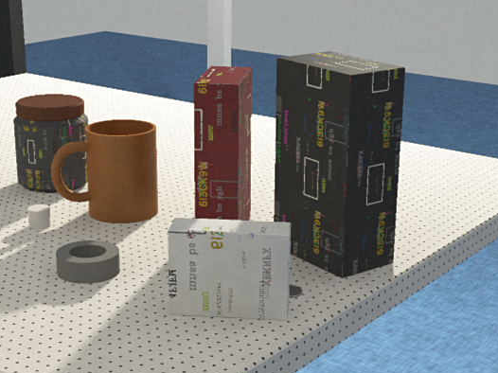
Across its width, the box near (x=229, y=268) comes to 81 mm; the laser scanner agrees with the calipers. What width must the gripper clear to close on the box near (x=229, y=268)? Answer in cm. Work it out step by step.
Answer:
Actual size = 8.1 cm (as stated)
Answer: 8.1 cm
